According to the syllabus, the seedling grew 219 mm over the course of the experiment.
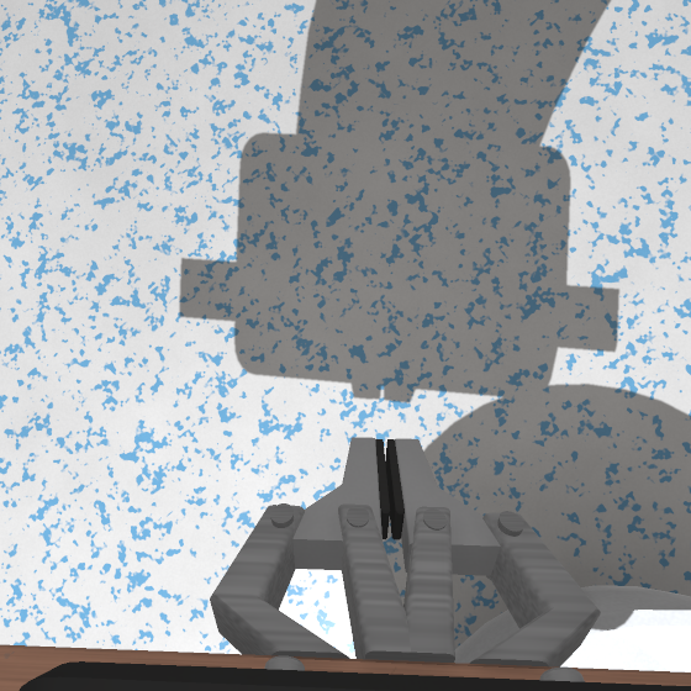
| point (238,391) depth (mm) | 119 |
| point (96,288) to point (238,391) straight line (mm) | 62 |
